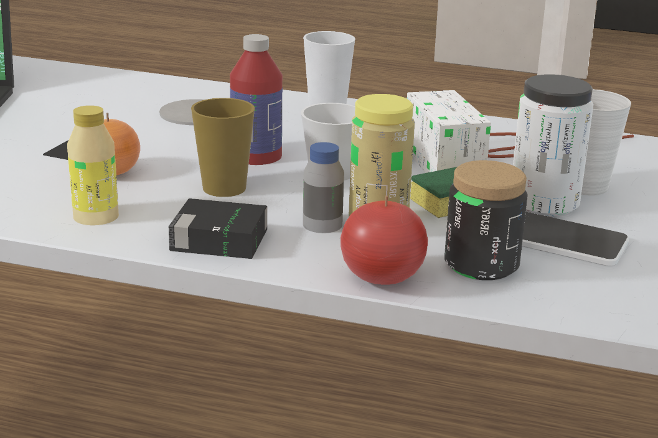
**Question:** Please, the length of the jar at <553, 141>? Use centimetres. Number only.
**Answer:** 15.6

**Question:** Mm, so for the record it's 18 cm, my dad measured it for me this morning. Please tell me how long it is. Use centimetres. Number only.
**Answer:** 18

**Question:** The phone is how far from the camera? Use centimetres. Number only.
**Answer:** 126.4

